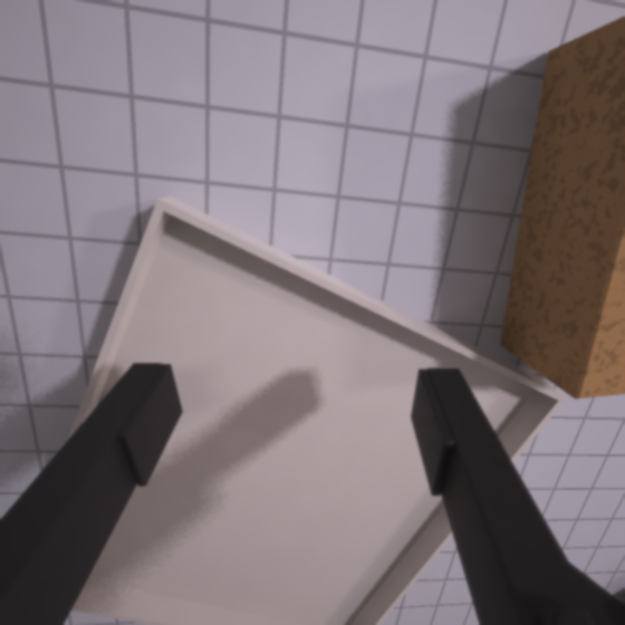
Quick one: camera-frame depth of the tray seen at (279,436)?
16.1 centimetres
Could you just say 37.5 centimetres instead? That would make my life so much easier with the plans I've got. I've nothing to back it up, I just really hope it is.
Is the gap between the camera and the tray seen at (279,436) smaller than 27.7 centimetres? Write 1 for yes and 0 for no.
1
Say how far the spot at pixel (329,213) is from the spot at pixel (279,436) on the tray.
9.9 centimetres
